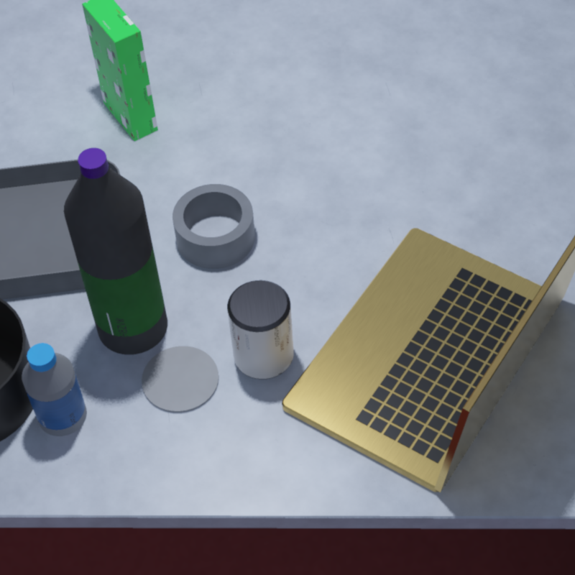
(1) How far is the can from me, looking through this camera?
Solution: ~1.45 meters
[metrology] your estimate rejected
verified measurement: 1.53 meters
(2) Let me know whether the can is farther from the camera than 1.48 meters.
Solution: yes
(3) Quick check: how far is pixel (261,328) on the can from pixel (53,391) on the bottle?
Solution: ~0.26 meters
